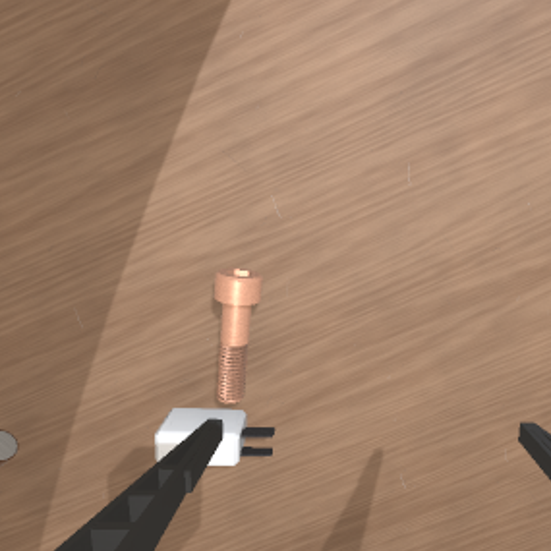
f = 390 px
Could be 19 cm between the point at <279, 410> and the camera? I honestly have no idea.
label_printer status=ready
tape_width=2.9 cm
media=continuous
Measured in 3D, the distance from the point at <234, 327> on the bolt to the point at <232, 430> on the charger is 6.2 cm.
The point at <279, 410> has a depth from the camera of 24.7 cm.
